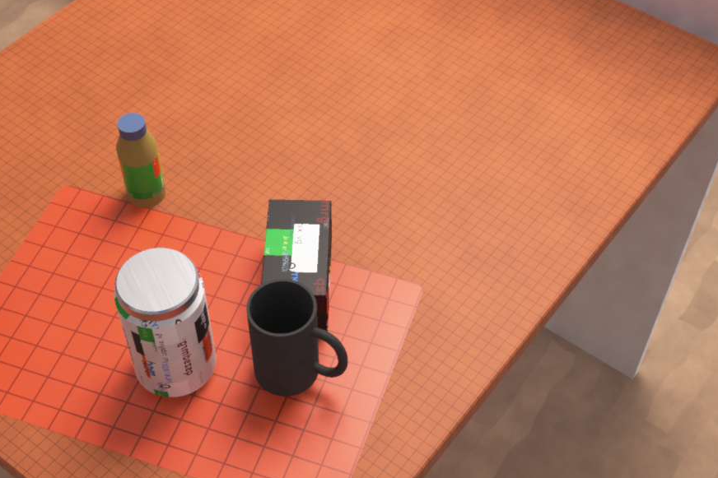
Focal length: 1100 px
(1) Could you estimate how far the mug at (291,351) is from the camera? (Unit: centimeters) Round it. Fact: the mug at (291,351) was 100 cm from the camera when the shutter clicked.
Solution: 100 cm.
